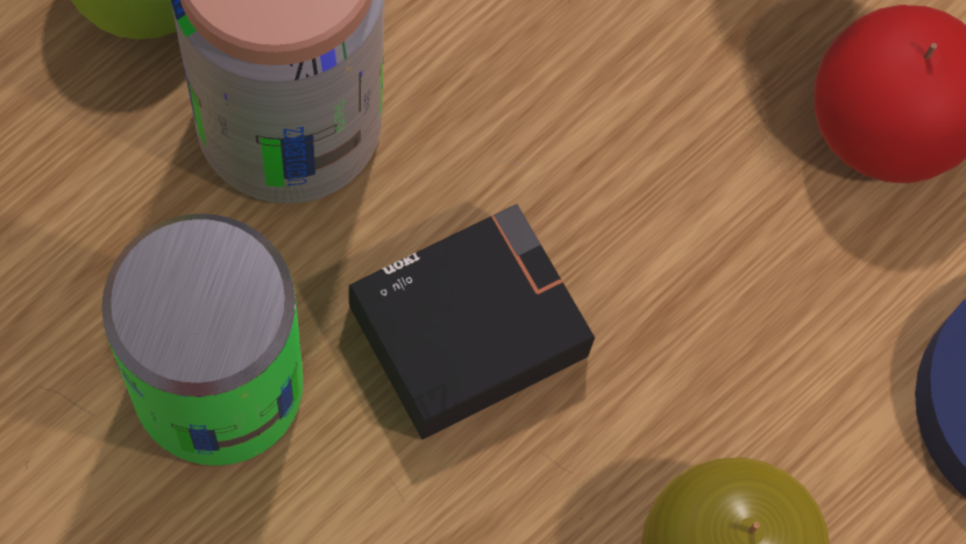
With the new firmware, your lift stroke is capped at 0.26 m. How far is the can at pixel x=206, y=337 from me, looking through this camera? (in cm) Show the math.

Actual size ≈ 7.0 cm
Opposite edges: (113, 351), (297, 328)
Apparent size = √((297 − 113)² + (351 − 328)²) = 185 px
Focal length ≈ 1930 px
Distance from the camera = focal length × actual size / apparent size = 1930 × 7.0 / 185 = 73.0 cm
